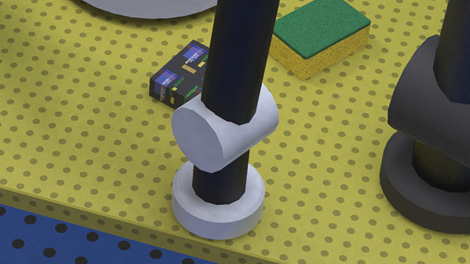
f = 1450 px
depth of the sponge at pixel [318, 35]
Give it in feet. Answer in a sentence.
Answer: I'd say 5.6 feet.
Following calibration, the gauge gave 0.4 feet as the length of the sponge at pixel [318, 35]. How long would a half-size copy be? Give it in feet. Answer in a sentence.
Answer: That comes to 0.2 feet.
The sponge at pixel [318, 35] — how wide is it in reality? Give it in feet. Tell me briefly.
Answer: 0.3 feet wide.
